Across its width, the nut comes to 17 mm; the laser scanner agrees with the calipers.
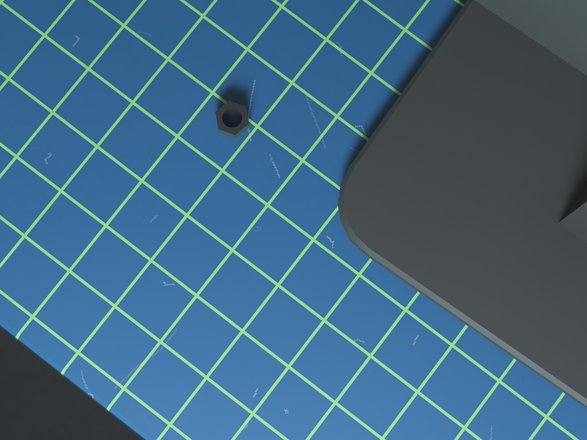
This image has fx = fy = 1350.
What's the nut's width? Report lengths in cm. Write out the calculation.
Actual size ≈ 1.7 cm (your figure)
There's nothing to calculate: the width is 1.7 cm.
